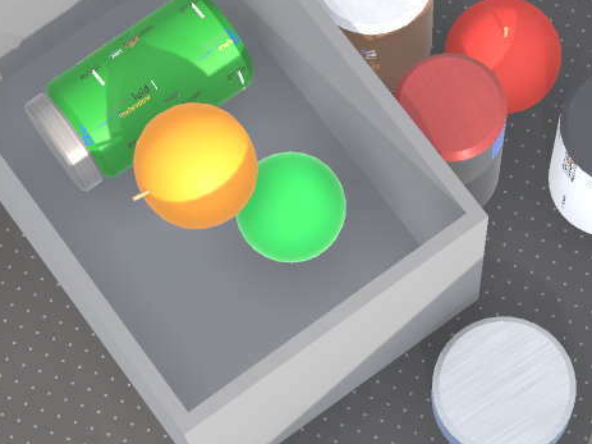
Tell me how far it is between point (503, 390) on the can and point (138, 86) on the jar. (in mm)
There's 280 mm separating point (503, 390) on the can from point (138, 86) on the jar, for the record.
280

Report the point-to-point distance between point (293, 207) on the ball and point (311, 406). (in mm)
116

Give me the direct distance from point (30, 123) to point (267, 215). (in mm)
182

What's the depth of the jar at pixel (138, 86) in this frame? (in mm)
1316

